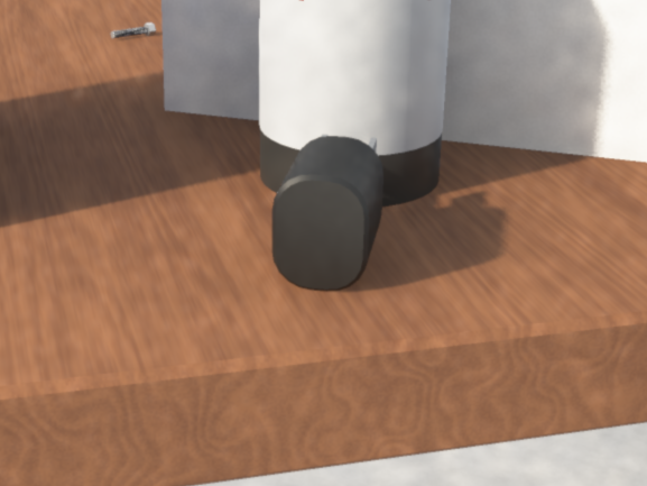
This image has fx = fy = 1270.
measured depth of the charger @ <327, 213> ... 29 cm
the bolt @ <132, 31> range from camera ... 50 cm
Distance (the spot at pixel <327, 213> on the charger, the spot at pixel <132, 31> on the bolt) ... 24 cm
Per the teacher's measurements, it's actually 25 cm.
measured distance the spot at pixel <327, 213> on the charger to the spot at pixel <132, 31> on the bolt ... 25 cm
